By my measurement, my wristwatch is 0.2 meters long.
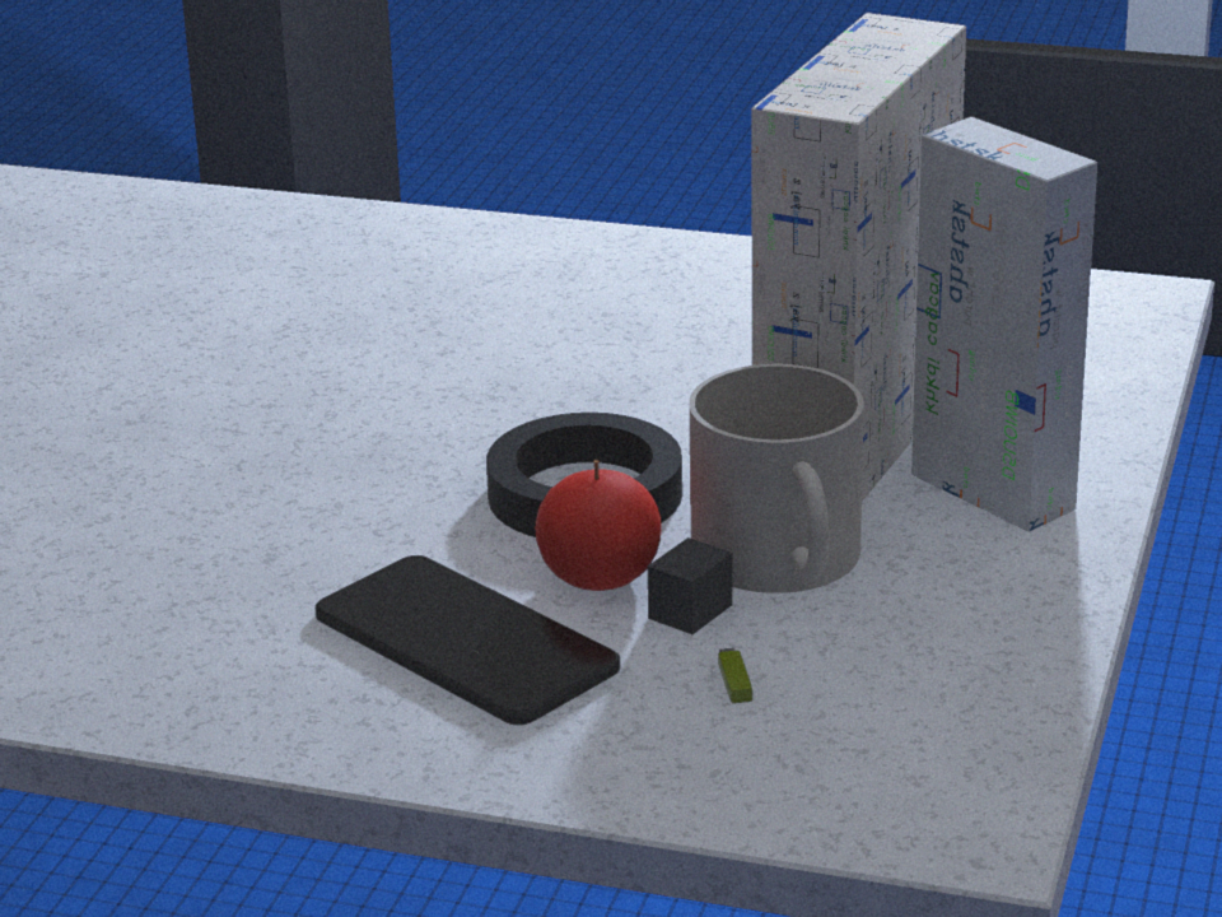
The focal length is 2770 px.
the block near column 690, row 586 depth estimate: 1.39 meters
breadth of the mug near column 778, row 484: 0.09 meters
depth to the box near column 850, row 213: 1.43 meters
